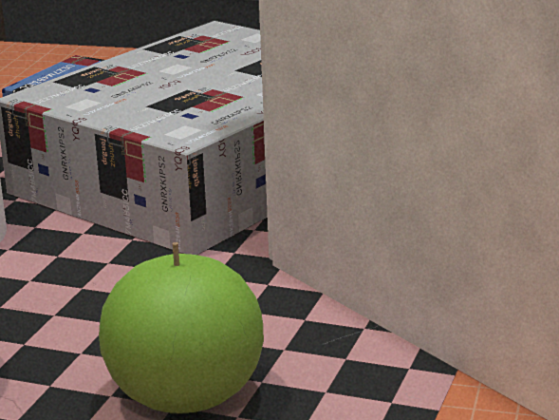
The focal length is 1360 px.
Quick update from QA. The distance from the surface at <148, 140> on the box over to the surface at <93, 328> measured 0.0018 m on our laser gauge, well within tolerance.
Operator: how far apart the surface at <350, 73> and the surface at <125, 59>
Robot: 0.272 m
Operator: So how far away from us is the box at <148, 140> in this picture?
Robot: 0.735 m
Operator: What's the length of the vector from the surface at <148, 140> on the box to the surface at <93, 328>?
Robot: It looks closer to 0.117 m, so I'd double-check that 0.0018 m.
